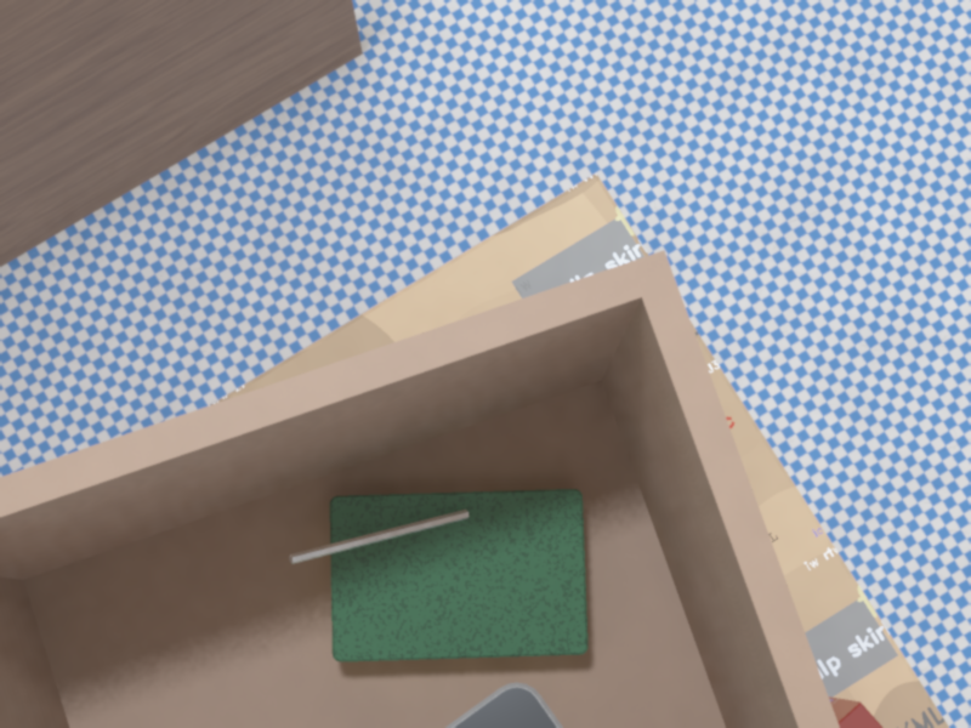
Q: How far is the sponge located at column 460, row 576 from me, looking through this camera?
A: Around 84.1 centimetres.
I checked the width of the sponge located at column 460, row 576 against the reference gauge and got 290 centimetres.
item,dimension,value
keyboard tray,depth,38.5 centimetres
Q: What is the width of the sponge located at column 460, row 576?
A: That 290 centimetres doesn't fit this picture. I'd estimate 7.1 centimetres.
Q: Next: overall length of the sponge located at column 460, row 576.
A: Maybe 11 centimetres.
